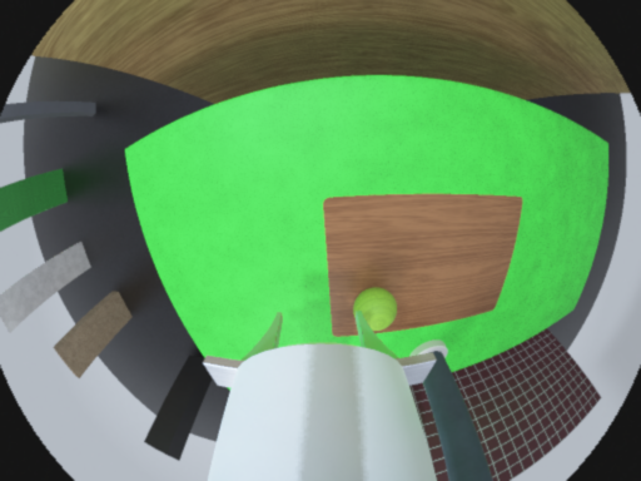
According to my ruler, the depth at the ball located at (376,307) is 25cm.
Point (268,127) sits 22.5cm from the camera.
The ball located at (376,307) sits 25cm from the camera.
